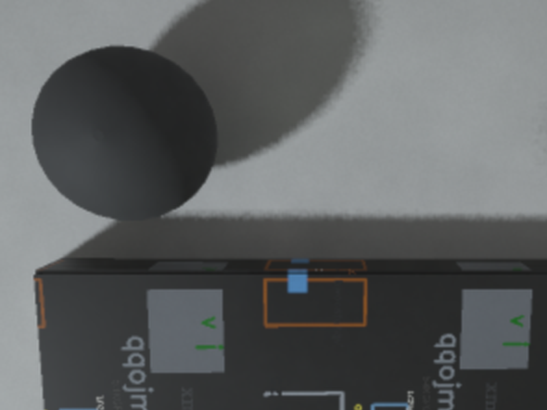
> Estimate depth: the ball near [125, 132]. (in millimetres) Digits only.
138
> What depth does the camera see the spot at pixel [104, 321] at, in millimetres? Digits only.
167
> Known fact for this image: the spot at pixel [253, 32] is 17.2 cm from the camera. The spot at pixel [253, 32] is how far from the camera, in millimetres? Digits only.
172
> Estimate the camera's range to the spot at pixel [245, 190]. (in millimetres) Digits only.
177
